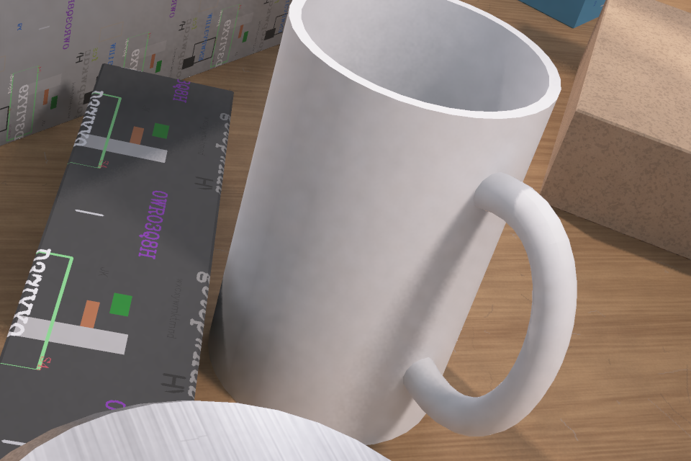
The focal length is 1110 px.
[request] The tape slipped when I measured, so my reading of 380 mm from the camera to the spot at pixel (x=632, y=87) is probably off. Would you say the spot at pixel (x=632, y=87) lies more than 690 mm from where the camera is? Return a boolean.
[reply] False
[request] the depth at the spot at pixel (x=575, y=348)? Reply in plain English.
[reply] The distance from the camera to the spot at pixel (x=575, y=348) is 368 mm.
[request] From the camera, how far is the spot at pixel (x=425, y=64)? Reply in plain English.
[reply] The distance between the lens and the spot at pixel (x=425, y=64) is 310 mm.
